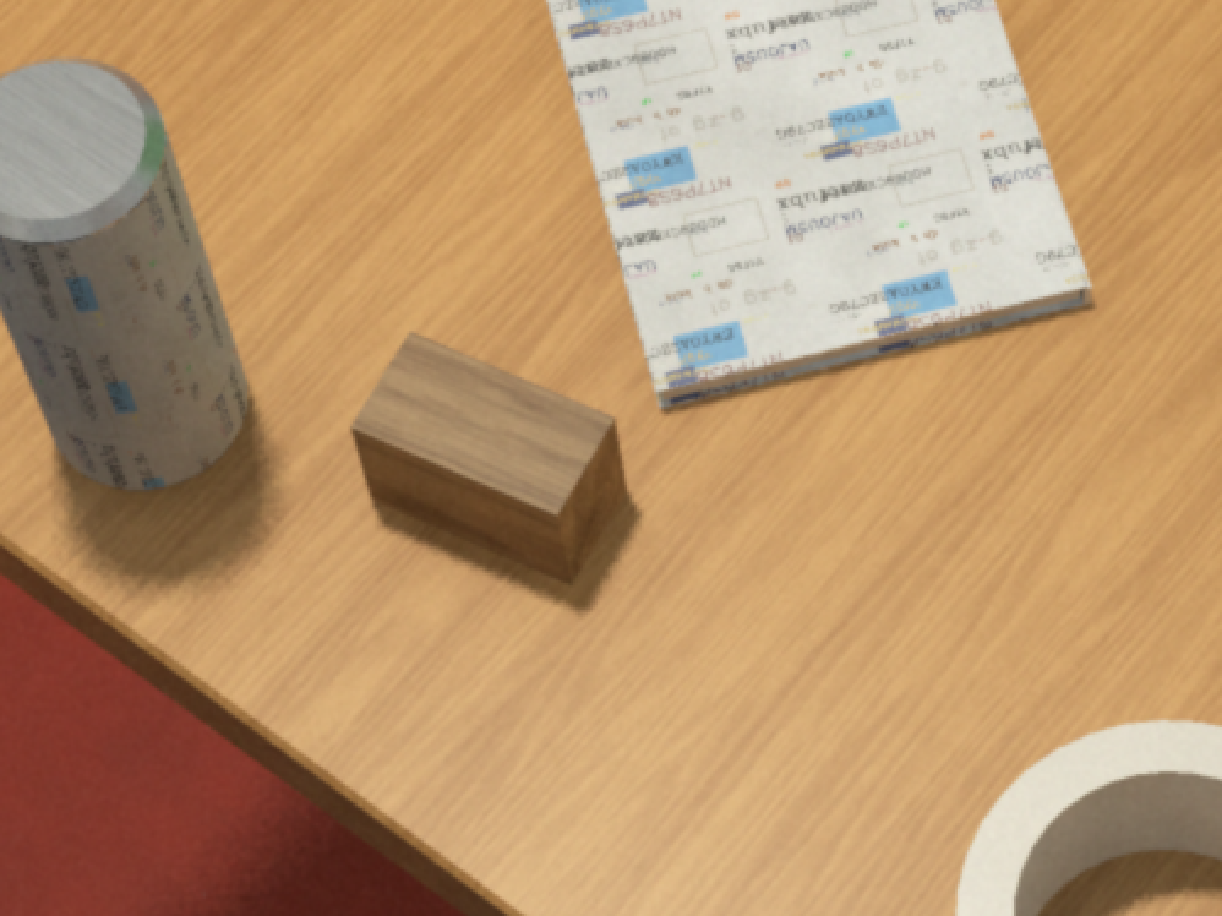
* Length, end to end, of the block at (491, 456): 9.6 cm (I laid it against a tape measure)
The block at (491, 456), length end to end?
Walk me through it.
Real size ≈ 9.6 cm, as given
No estimate is needed, so the answer is 9.6 cm.
